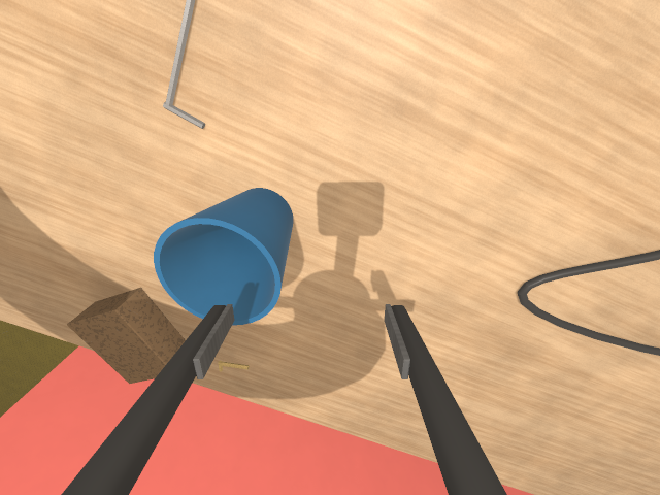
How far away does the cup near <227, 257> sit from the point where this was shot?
~19cm
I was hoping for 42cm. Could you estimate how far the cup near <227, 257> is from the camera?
~19cm
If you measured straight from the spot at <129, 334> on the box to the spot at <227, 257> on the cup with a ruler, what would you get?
~13.3cm
